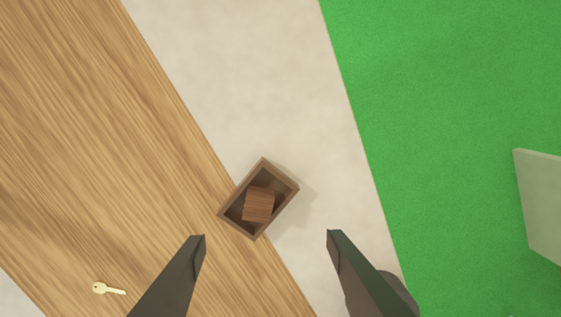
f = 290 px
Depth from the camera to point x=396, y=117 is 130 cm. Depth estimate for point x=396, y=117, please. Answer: In camera coordinates, point x=396, y=117 has a depth of 130 cm.
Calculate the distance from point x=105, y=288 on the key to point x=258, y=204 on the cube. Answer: Point x=105, y=288 on the key and point x=258, y=204 on the cube are 27.6 cm apart.
